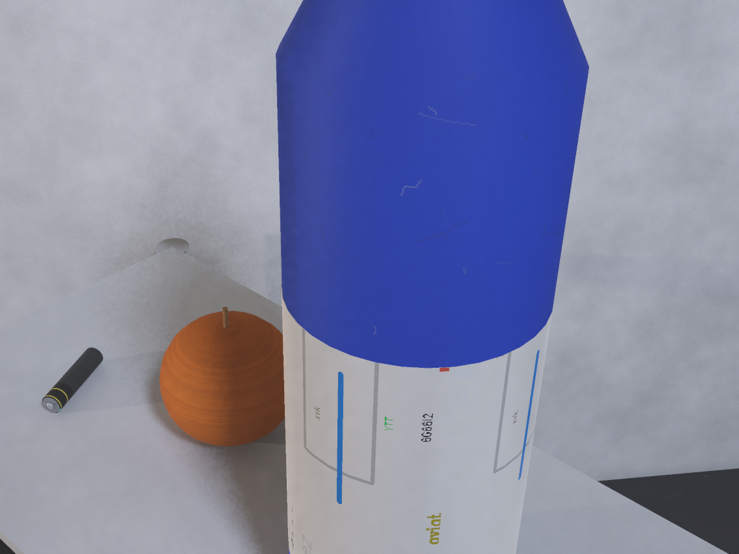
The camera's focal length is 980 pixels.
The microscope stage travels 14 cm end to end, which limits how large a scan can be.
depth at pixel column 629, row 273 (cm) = 74
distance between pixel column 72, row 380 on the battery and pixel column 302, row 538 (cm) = 21
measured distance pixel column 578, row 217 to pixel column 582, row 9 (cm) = 15
